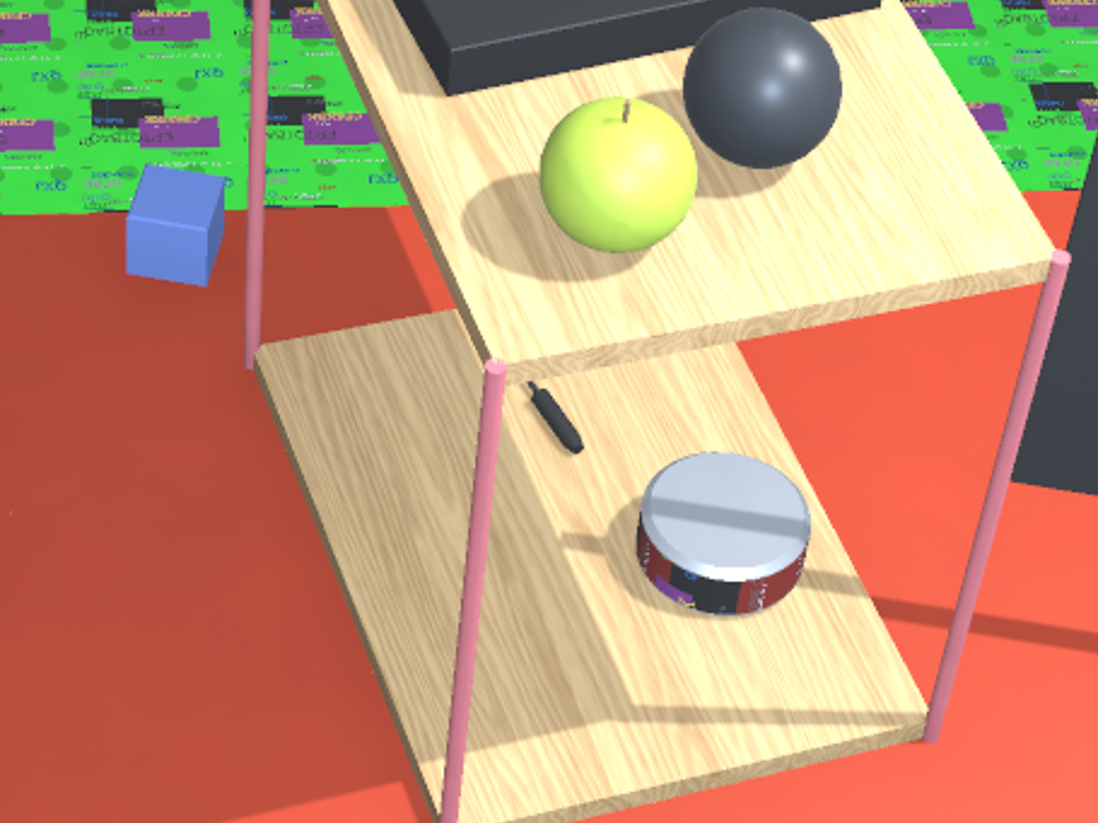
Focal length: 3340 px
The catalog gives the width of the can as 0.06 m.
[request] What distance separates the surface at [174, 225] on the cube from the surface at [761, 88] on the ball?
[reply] 0.36 m
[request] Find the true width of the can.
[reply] 0.06 m
